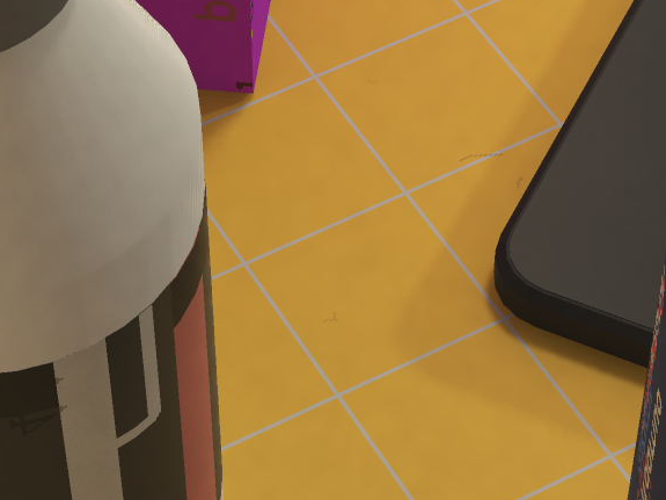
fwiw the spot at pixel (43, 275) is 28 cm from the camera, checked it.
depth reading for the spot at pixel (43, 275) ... 28 cm.
